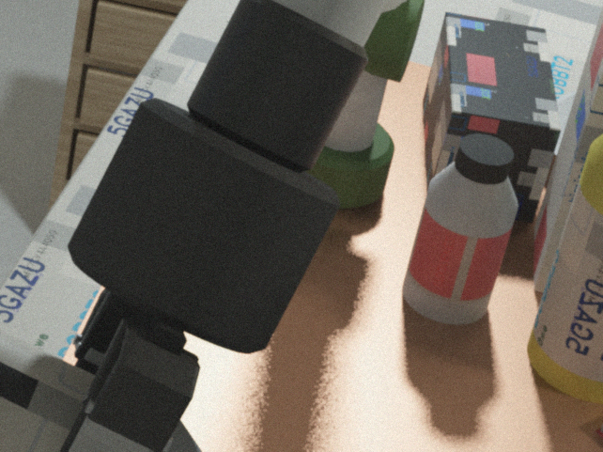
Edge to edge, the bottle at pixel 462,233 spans 5 centimeters.
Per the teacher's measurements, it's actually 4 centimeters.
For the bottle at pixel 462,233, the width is 4 centimeters.
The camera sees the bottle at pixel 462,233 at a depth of 91 centimeters.
